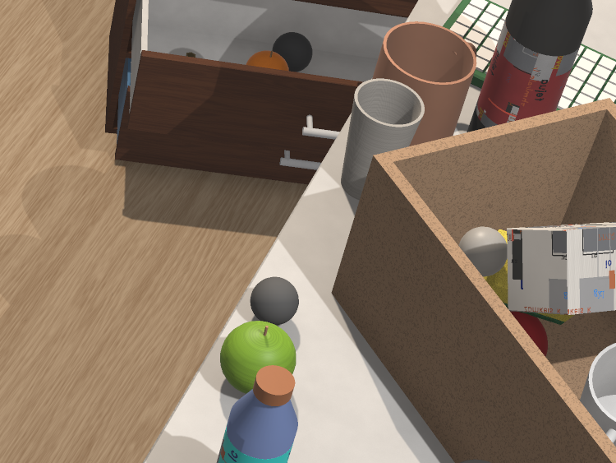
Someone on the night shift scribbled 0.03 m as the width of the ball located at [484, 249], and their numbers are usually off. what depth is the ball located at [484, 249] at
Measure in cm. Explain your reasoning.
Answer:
Real span ≈ 3.5 cm
Opposite edges: (470, 261), (502, 236)
Apparent span = √((502 - 470)² + (261 - 236)²) = 41 px
Focal length ≈ 2080 px
Distance = focal length · real span / apparent span = 2080 · 3.5 / 41 = 177.6 cm
